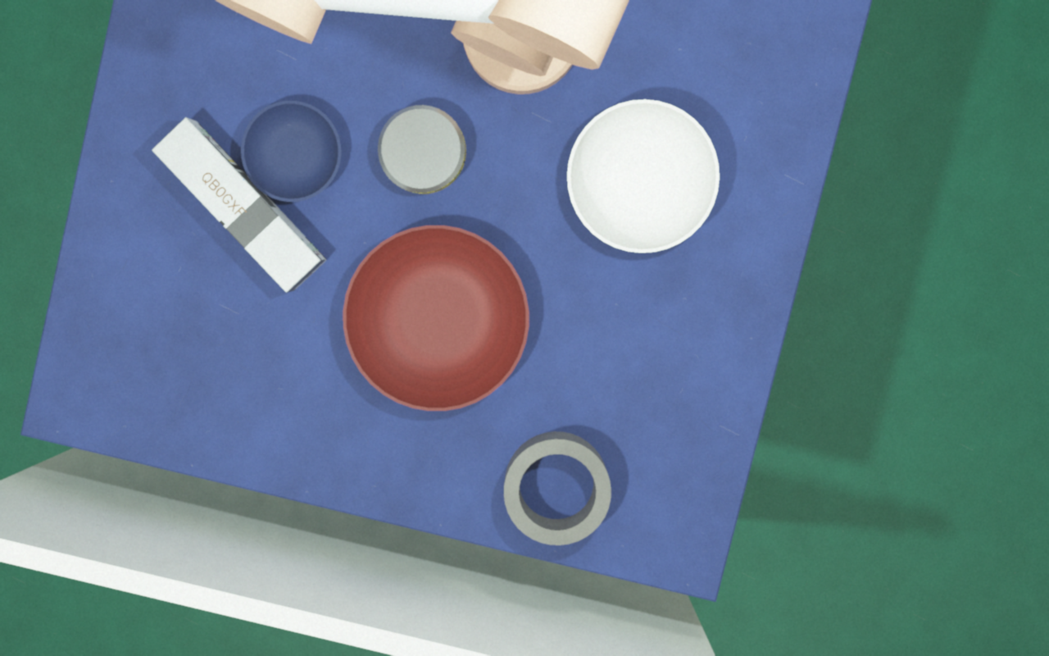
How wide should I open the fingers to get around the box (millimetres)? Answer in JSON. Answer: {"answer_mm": 49}
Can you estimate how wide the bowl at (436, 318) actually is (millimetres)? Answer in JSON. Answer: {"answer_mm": 182}
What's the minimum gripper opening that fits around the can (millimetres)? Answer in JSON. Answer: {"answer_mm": 86}
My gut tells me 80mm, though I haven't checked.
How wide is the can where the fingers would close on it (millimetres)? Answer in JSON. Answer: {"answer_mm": 86}
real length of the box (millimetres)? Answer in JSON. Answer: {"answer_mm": 192}
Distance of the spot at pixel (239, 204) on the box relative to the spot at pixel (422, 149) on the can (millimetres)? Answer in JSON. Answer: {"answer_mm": 185}
